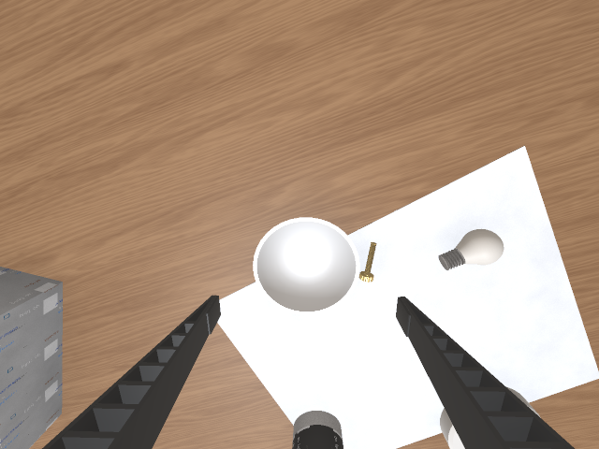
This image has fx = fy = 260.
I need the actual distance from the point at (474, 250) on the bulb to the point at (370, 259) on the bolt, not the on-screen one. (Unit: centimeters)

7.7 cm

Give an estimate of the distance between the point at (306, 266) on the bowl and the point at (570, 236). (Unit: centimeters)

Straight line: 22 cm.

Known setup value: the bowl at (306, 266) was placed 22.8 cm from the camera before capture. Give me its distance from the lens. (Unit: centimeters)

22.8 cm.

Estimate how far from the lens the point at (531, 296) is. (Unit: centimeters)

Depth: 23.3 cm.

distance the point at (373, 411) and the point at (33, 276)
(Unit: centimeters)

I get 35.8 cm.

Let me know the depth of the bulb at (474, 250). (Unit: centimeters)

19.8 cm from the camera.

